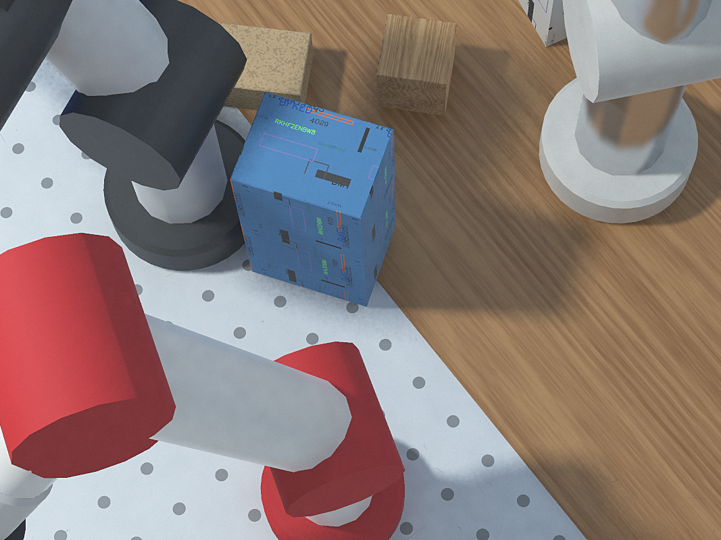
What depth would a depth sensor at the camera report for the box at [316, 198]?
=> Approximately 1039 millimeters
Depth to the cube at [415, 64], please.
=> Approximately 1197 millimeters
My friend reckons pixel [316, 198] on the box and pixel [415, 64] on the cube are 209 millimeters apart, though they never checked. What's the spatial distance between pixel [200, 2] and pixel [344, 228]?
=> Approximately 305 millimeters
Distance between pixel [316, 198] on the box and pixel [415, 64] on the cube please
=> Approximately 200 millimeters
